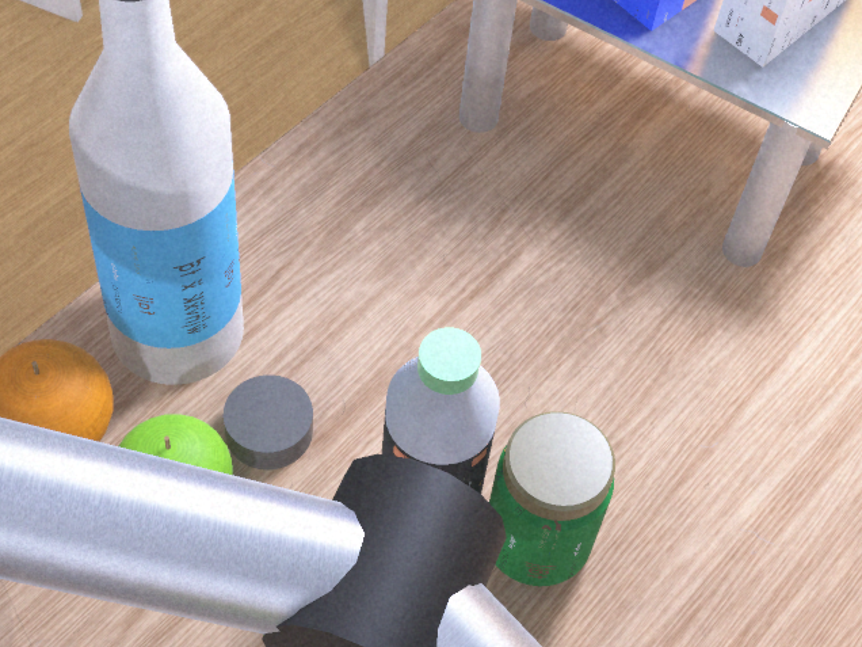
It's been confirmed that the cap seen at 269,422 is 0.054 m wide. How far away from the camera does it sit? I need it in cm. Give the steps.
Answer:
Physical size ~ 5.4 cm, as given
Endpoints: (224, 421), (312, 421)
Size in pixels = 312 - 224 = 88 px
Focal length ~ 1520 px
Distance from the camera = focal length * physical size / size in pixels = 1520 * 5.4 / 88 = 93.3 cm
